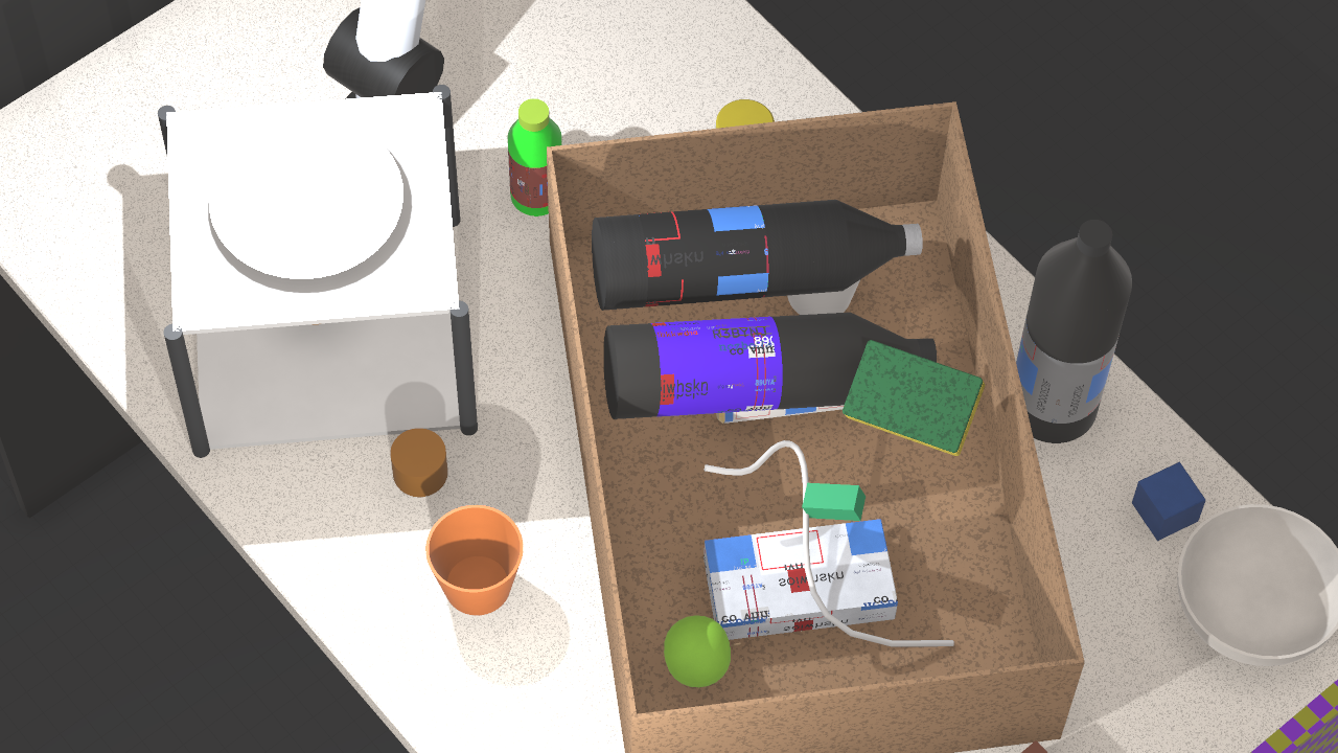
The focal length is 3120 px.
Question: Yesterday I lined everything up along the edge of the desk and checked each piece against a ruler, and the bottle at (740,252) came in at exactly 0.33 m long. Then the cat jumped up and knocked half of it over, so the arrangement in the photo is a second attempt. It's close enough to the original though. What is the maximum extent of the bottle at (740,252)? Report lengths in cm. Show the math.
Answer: Real span = 33.0 cm (given)
No estimate is needed, so the answer is 33.0 cm.
